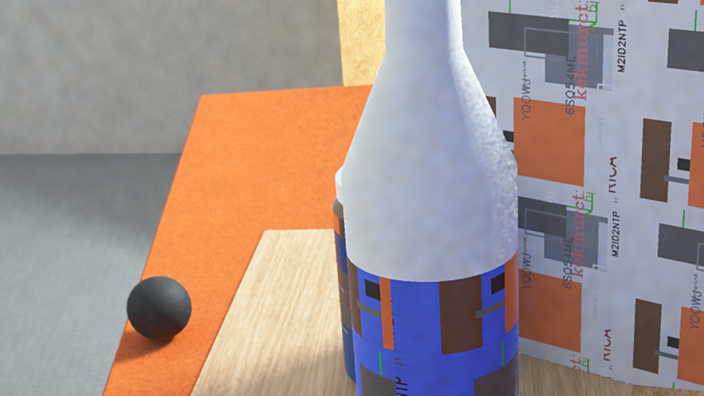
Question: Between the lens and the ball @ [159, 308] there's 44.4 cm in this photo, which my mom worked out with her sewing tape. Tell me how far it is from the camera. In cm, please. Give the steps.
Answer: Depth = 44.4 cm (from the question)
Answer: 44.4 cm
